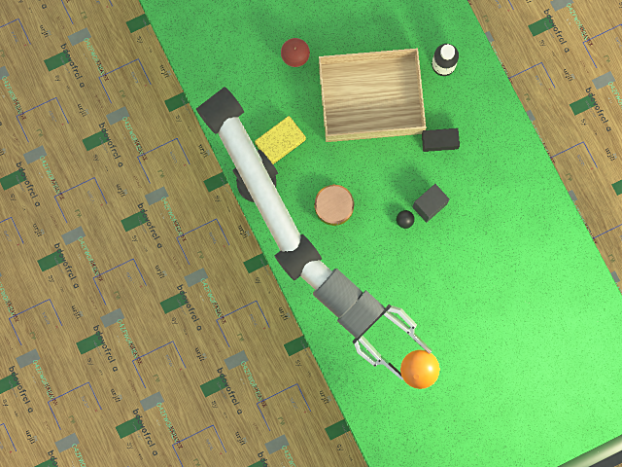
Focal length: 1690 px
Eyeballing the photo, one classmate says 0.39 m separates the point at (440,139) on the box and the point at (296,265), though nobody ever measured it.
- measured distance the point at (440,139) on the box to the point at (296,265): 0.5 m
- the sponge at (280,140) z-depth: 3.65 m
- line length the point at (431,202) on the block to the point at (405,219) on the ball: 0.07 m
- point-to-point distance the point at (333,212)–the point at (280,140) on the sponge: 0.2 m
